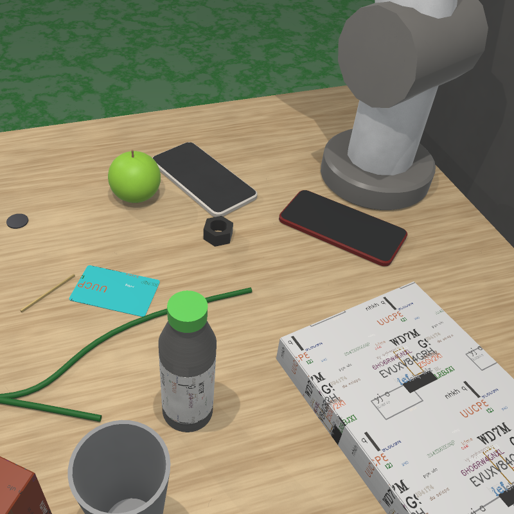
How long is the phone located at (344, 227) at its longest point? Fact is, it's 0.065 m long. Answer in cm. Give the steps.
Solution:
True size = 6.5 cm (from the question)
There's nothing to calculate: the length is 6.5 cm.
